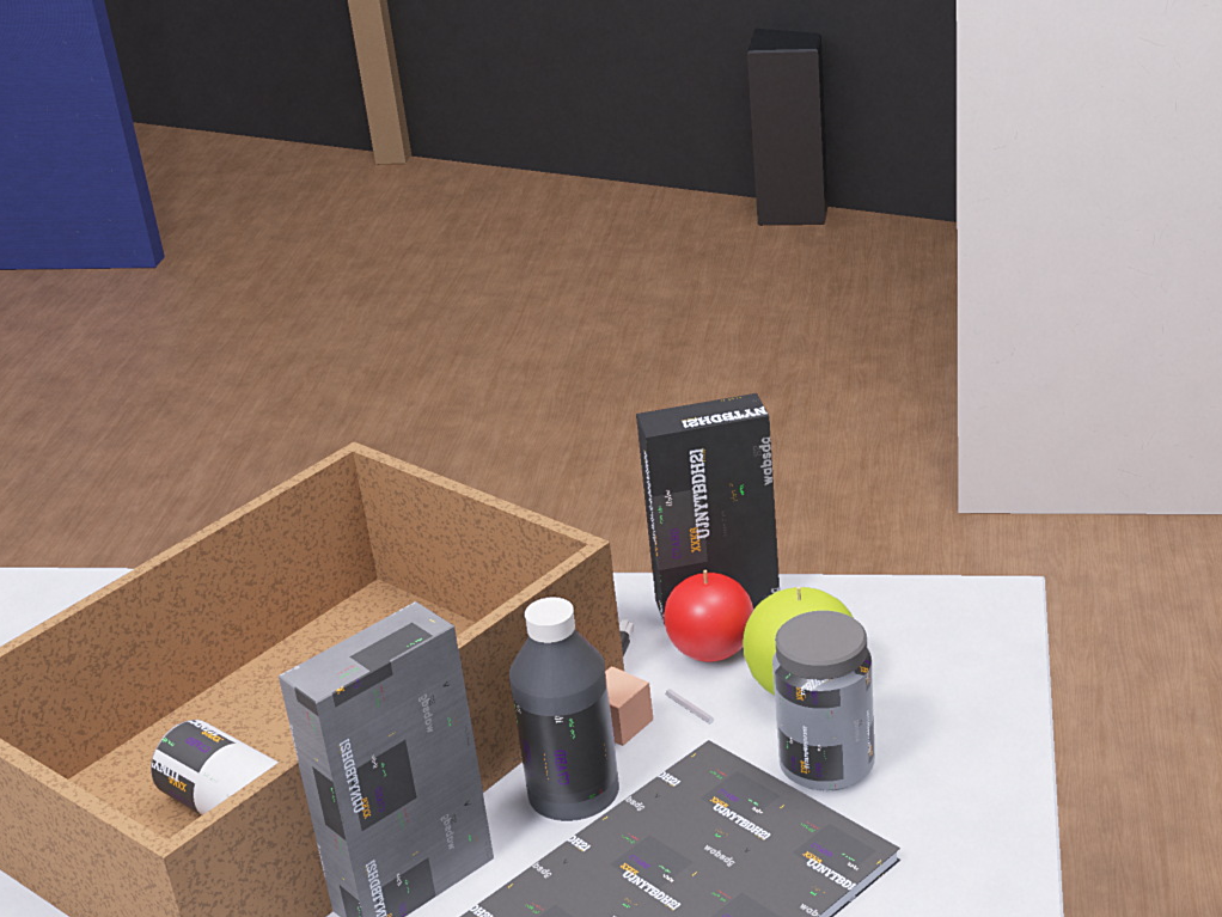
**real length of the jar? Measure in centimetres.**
12

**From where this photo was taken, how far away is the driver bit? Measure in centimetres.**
133

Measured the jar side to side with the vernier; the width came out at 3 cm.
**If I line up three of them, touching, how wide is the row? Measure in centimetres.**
9

